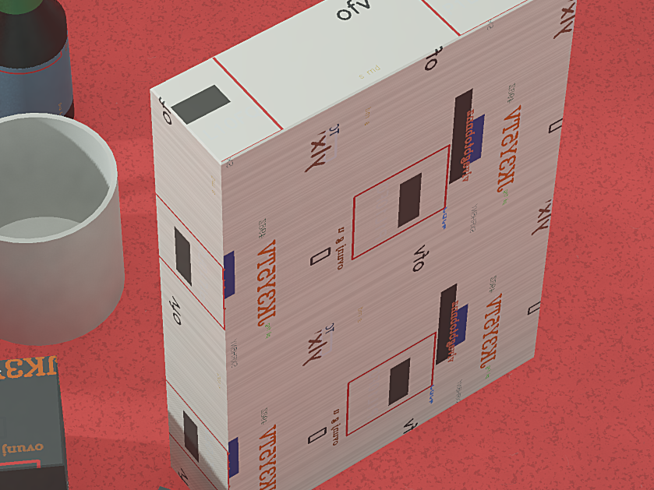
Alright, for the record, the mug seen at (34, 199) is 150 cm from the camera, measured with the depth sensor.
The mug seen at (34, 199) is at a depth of 150 cm.
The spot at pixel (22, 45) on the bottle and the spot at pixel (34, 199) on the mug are 8.7 cm apart.
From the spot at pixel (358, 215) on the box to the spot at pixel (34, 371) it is 21.2 cm.
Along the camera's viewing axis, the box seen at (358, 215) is 125 cm out.
